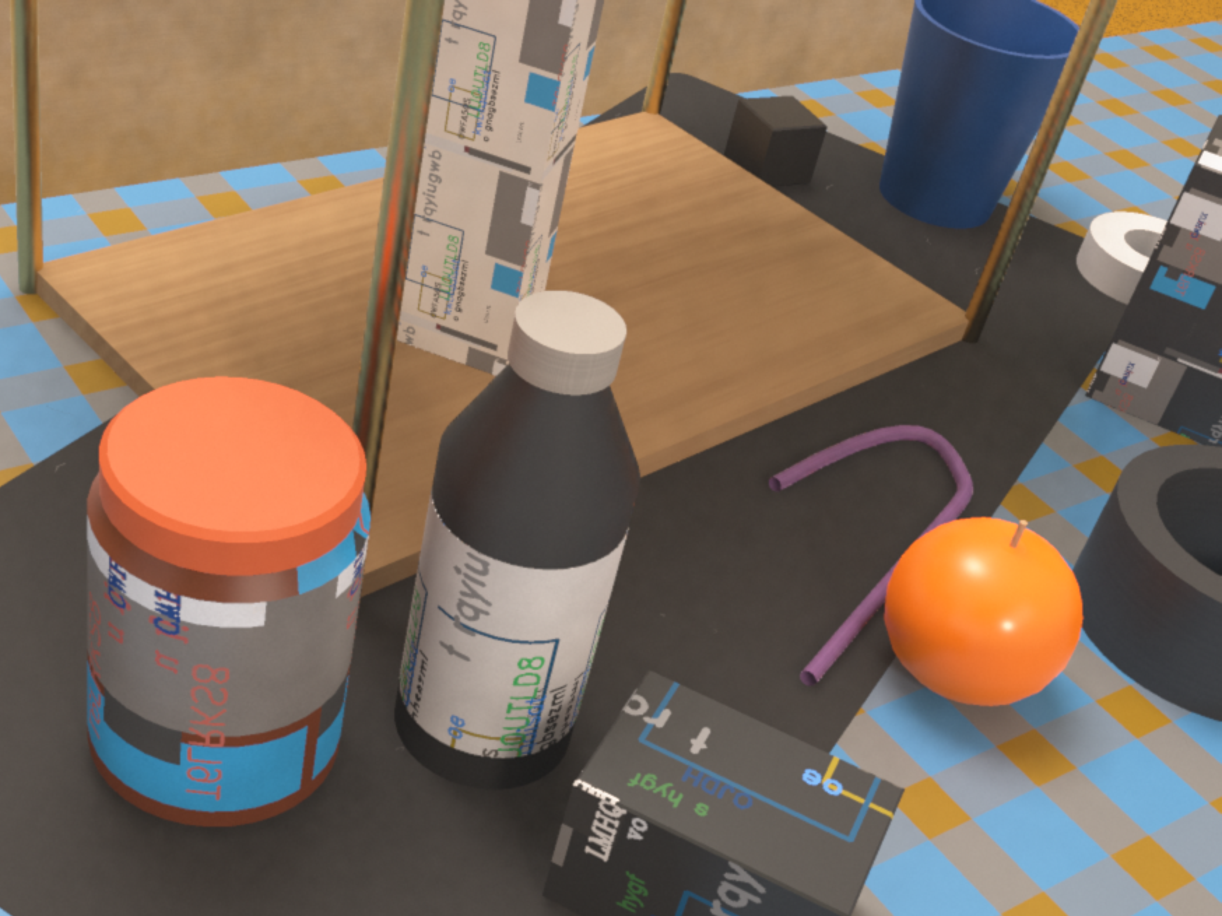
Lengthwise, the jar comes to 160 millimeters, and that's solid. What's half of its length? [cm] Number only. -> 8
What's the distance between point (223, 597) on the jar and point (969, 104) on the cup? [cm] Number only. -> 66.3
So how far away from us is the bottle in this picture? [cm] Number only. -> 56.5
